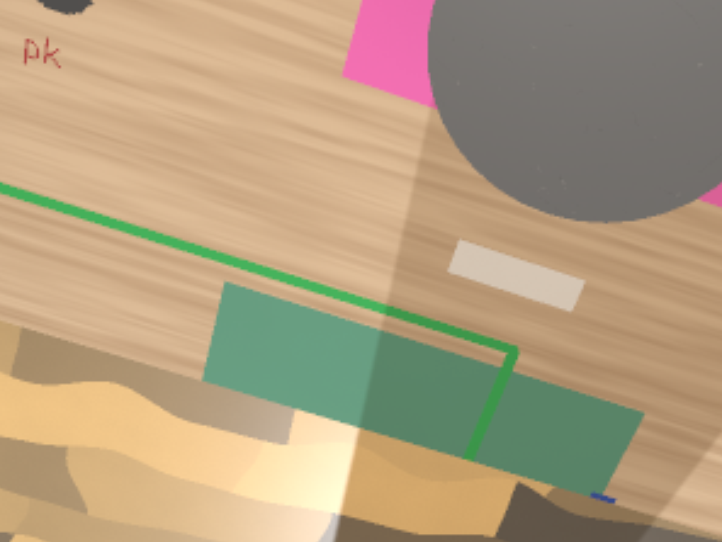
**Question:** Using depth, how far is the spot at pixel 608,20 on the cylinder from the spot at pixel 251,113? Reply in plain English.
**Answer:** Looks like 132 millimeters.

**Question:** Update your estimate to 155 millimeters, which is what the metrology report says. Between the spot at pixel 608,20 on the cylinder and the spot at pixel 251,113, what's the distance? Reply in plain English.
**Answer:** Using the given value, 155 millimeters.

